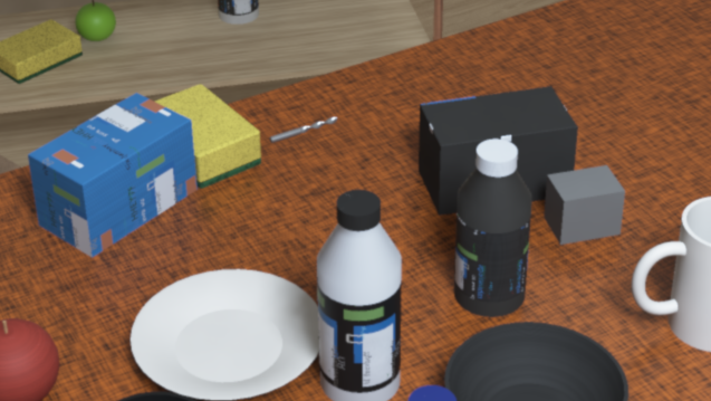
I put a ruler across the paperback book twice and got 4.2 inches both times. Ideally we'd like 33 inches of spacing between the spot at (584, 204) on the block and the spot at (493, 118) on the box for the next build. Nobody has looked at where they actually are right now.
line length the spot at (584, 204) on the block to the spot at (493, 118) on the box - 4.2 inches
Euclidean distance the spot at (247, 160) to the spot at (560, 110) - 10.9 inches
